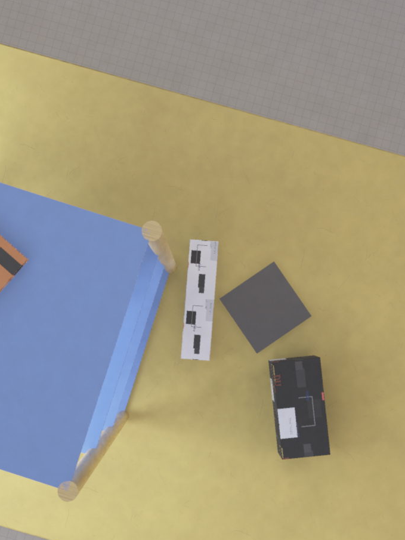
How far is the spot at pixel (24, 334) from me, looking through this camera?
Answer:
The camera sees the spot at pixel (24, 334) at a depth of 931 millimeters.
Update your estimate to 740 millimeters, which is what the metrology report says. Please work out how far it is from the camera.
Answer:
The camera is separated from the spot at pixel (24, 334) by 740 millimeters.
